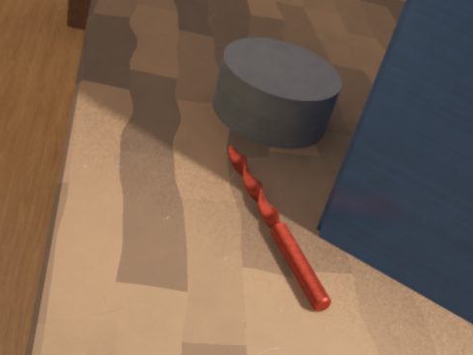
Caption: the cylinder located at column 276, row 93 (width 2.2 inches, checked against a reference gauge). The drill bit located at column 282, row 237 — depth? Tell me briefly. 10.4 inches.
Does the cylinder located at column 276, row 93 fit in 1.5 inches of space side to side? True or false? false
